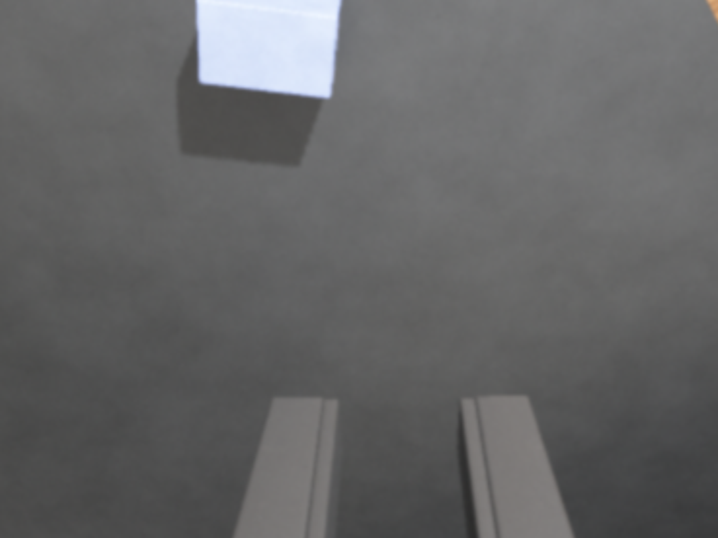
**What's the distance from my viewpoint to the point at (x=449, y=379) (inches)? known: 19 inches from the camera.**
19

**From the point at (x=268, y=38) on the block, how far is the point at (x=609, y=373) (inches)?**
14.3

